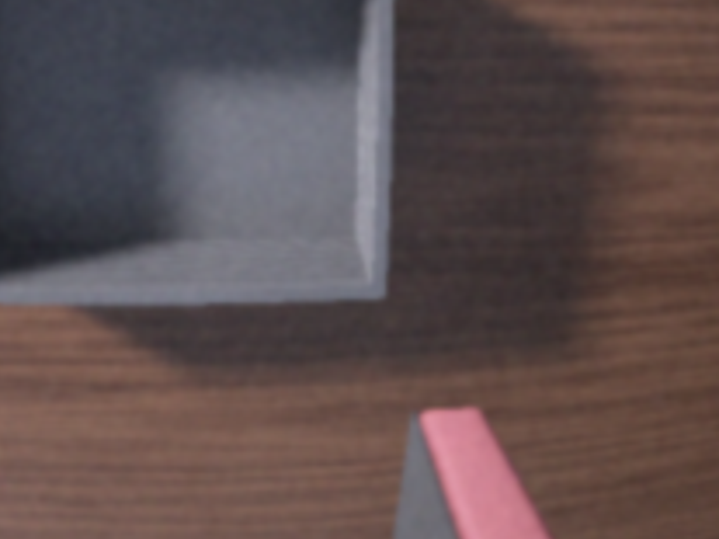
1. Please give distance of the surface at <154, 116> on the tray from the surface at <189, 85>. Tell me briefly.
Looks like 1.3 cm.
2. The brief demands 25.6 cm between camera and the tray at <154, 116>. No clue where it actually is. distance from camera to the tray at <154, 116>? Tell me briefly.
Roughly 23.3 cm.
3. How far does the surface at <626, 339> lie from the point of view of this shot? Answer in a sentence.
It's roughly 29 cm from the lens.
